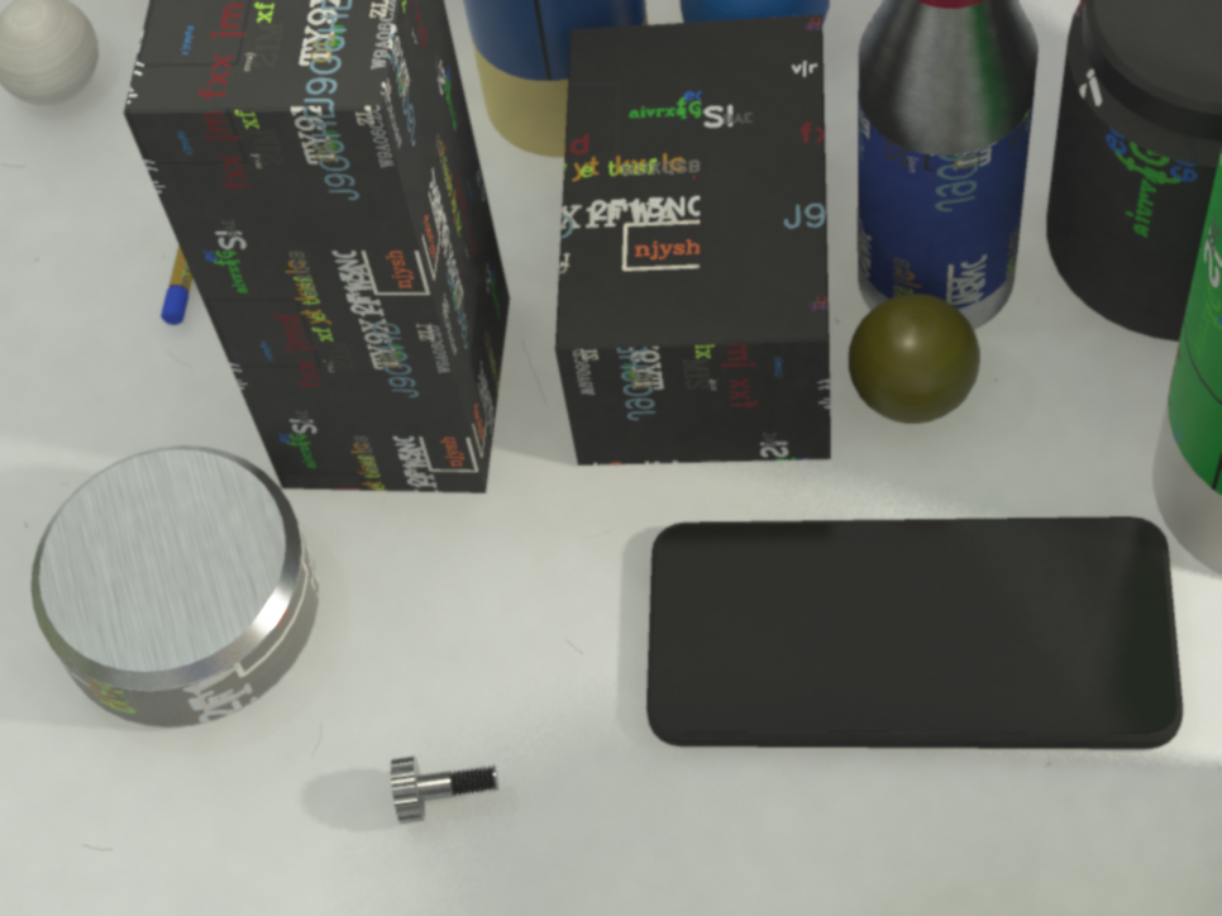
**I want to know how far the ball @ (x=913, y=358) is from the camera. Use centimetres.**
68

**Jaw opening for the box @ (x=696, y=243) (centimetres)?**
7.9

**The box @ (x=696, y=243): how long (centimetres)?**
13.8

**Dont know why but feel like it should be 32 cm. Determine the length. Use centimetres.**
13.8

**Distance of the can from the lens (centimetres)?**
68.6

